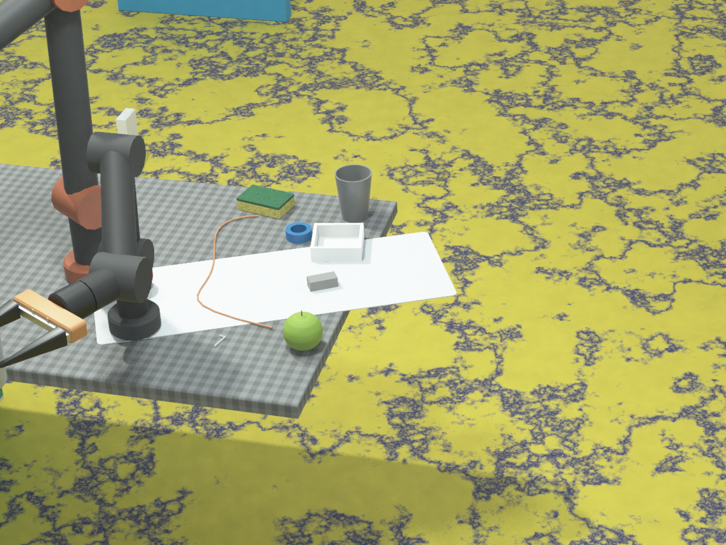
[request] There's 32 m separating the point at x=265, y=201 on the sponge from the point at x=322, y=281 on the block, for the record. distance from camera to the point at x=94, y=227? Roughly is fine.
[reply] 277 cm
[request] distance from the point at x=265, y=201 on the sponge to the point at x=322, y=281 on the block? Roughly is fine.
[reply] That 32 m doesn't fit this picture. I'd estimate 32 cm.
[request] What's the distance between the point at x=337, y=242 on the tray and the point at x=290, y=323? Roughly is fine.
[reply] 37 cm
